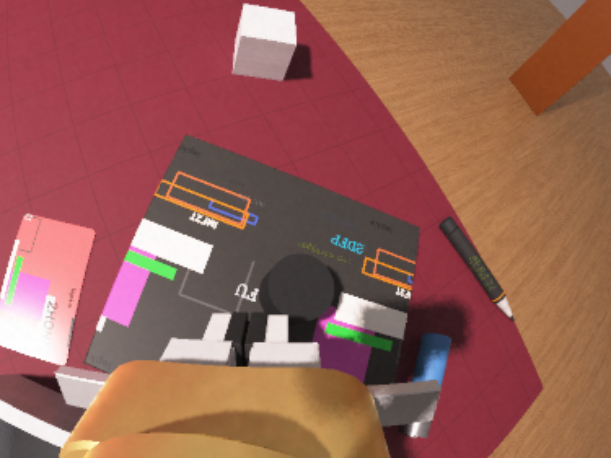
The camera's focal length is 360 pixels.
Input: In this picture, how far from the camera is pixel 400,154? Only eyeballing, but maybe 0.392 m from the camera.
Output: The depth is 0.297 m.
